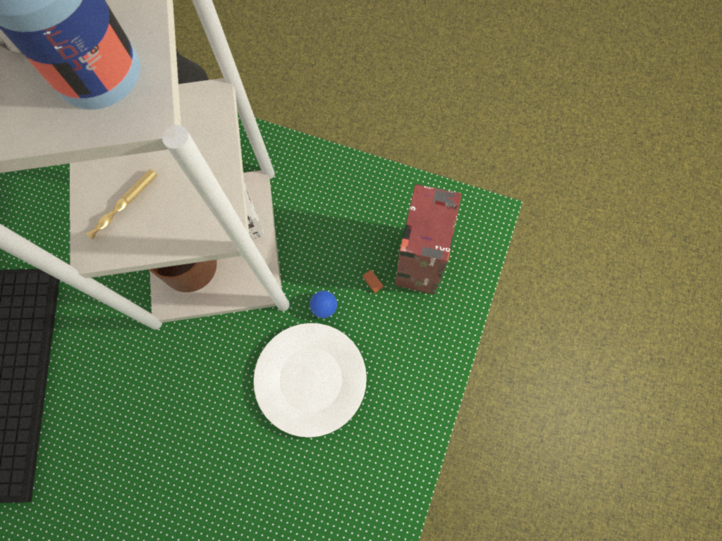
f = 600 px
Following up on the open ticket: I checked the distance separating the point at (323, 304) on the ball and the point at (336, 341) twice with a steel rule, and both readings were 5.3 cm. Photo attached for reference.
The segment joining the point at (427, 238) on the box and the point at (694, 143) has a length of 130 cm.
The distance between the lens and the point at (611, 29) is 173.2 cm.
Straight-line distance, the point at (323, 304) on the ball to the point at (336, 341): 5.3 cm.
